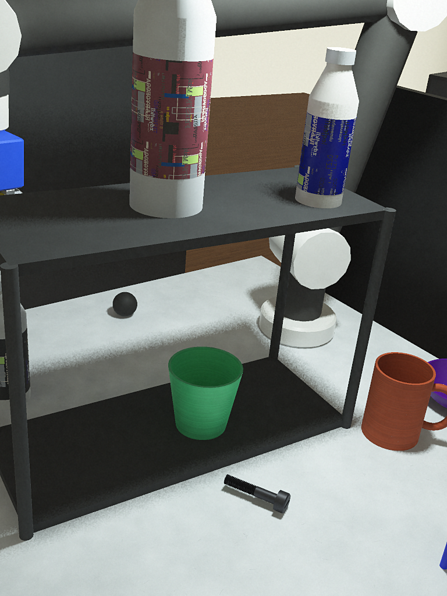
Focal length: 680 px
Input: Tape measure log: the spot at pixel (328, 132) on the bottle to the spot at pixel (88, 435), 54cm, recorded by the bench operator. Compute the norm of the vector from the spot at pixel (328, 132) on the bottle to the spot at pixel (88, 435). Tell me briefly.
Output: Straight line: 54cm.
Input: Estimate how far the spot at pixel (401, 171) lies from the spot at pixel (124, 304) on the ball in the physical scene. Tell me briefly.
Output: Straight line: 70.5cm.
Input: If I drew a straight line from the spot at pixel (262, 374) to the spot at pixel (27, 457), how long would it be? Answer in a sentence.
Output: I get 49.6cm.
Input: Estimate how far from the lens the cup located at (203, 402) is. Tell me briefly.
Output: 95.9cm from the camera.
